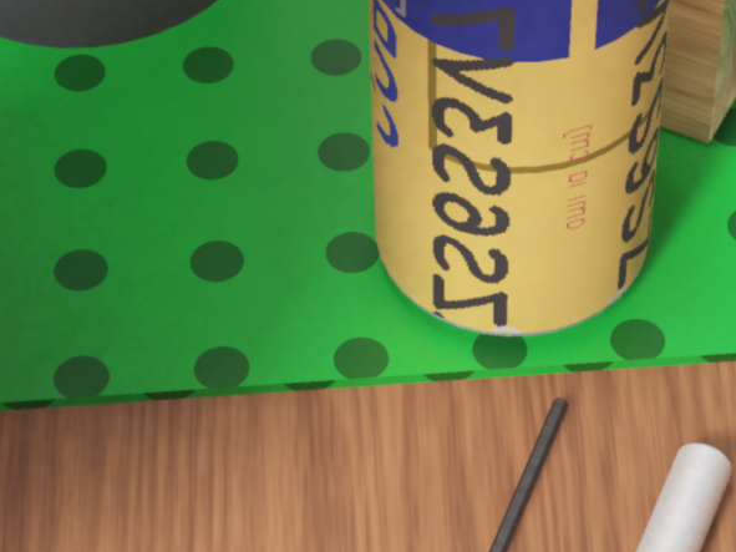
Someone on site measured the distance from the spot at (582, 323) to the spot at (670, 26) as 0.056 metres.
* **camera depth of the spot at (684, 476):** 0.463 metres
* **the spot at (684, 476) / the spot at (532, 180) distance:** 0.056 metres
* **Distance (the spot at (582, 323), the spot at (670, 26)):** 0.056 metres
